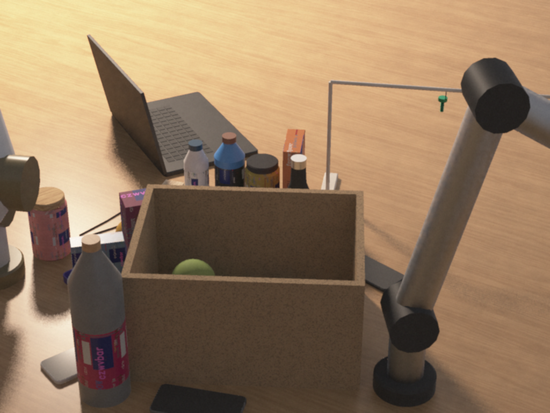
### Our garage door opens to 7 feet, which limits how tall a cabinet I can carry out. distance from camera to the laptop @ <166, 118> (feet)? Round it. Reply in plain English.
9 feet or so.

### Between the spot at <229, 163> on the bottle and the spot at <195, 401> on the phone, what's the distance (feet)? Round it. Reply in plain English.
Just about 2 feet.

